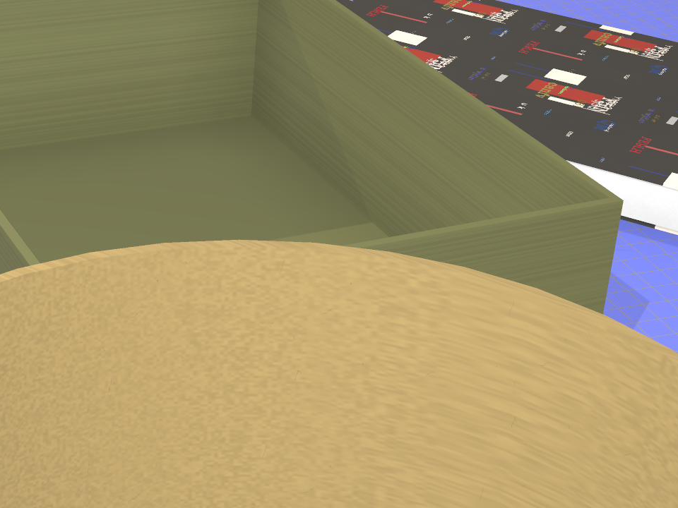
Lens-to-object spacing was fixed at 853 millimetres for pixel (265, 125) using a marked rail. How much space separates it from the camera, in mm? In camera coordinates, pixel (265, 125) has a depth of 853 millimetres.
